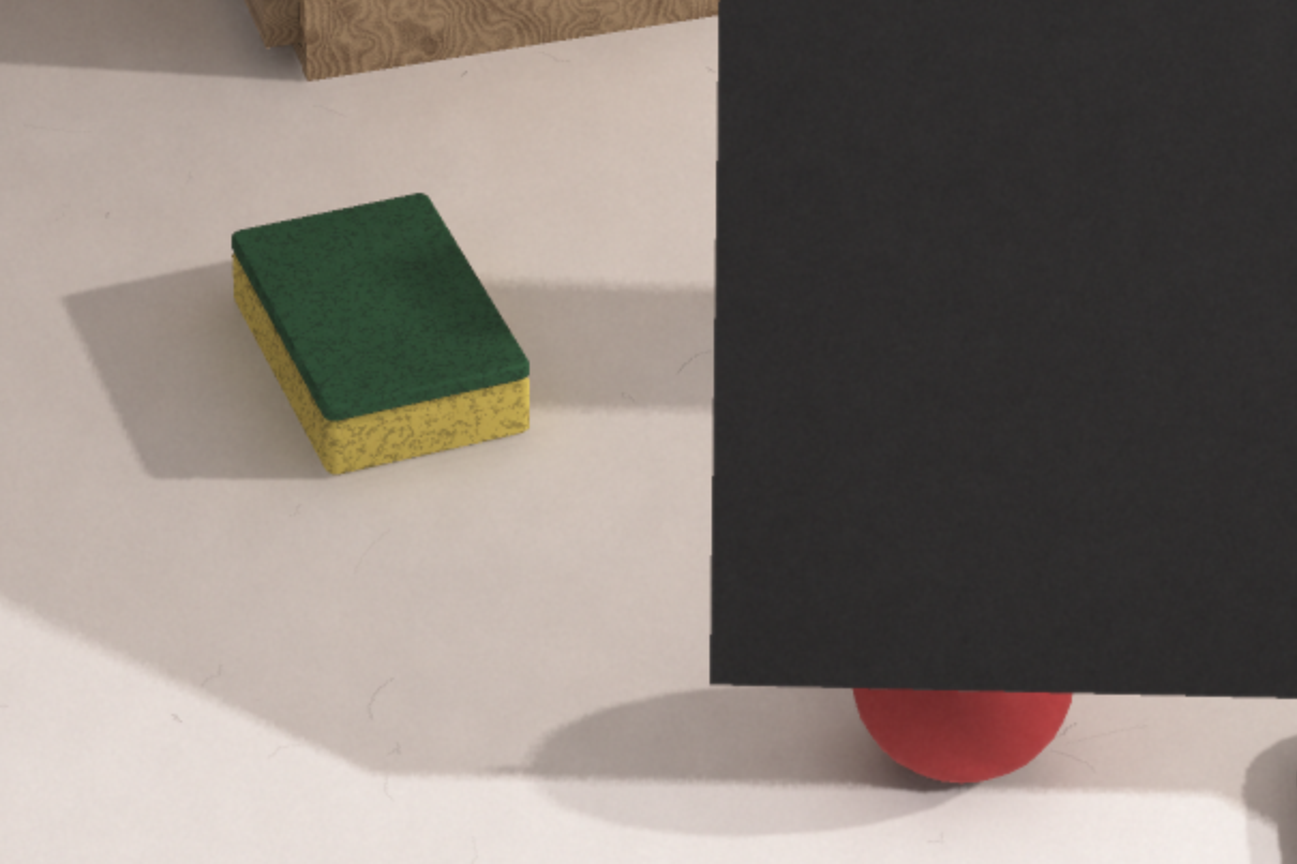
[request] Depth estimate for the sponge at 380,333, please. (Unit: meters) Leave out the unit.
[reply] 1.5
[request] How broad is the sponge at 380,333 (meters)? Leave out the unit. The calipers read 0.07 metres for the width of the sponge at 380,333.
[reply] 0.07
